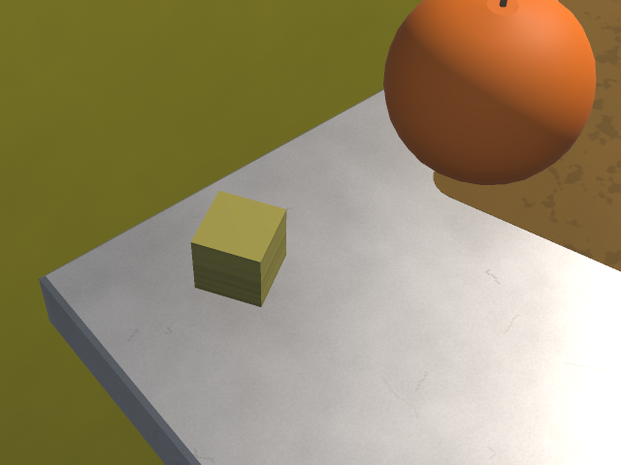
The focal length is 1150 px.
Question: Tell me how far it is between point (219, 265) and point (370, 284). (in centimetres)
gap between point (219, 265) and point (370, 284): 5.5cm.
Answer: No need to estimate: it's 5.5cm.

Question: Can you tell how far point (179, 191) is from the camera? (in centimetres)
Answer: The depth is 70.4cm.

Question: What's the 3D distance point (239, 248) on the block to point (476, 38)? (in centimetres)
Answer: It comes to 10.7cm.

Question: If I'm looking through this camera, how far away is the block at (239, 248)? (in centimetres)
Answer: It's 38.2cm away.

